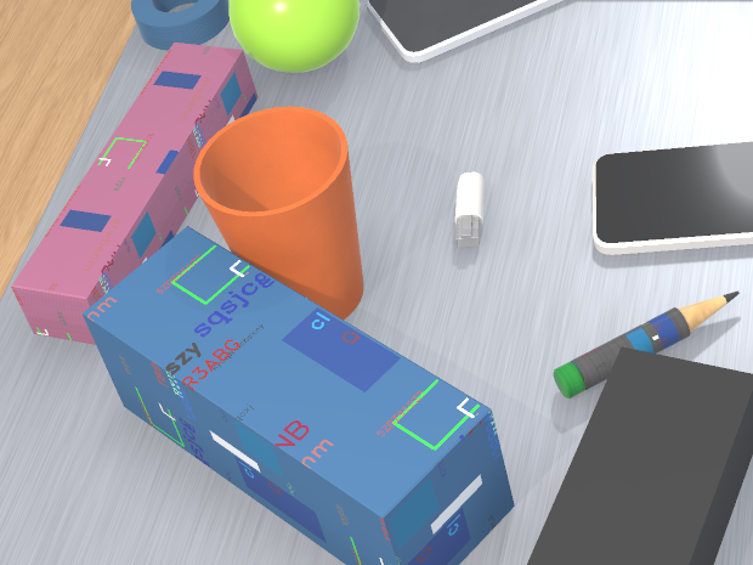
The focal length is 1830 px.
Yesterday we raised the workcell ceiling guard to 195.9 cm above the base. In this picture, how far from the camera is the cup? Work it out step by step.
True size ≈ 6.6 cm
Opposite edges: (216, 224), (353, 208)
Apparent size = √((353 − 216)² + (224 − 208)²) = 138 px
Distance = focal length × true size / apparent size = 1830 × 6.6 / 138 = 87.5 cm
